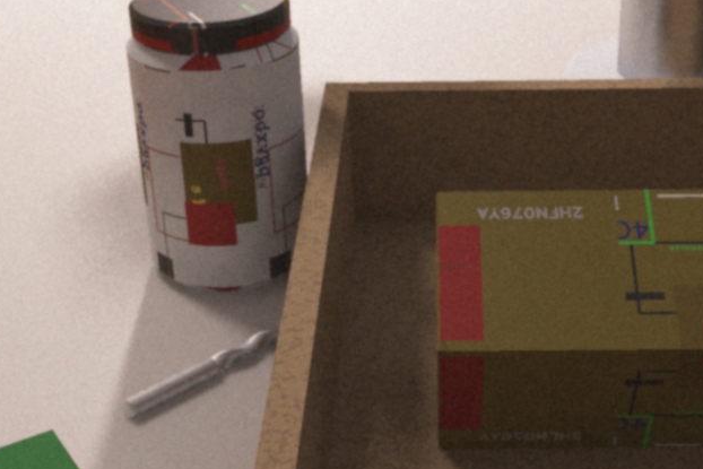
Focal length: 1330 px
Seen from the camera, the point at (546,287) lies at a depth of 469 millimetres.
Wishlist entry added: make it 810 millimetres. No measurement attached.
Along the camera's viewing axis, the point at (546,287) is 469 millimetres out.
